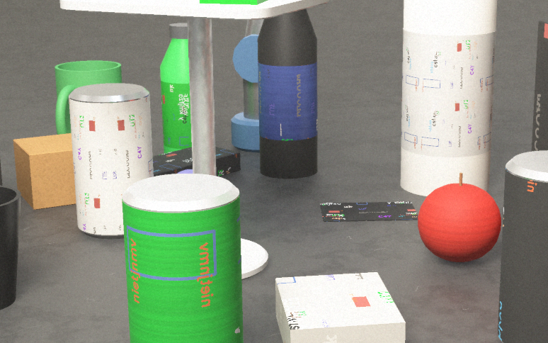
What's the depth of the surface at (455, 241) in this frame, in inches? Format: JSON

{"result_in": 31}

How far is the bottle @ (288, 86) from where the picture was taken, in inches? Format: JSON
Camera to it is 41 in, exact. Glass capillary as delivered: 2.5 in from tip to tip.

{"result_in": 41}

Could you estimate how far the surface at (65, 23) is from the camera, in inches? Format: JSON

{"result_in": 90.4}

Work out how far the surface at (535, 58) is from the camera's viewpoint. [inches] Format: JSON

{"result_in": 70.4}

